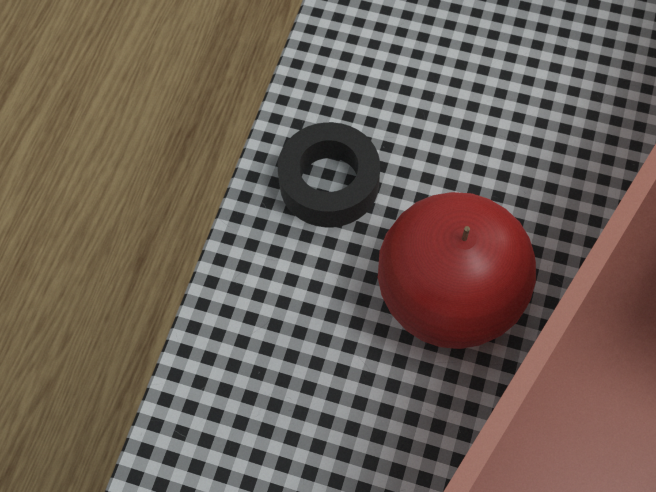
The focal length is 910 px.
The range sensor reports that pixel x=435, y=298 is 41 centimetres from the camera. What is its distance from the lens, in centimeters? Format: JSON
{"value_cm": 41}
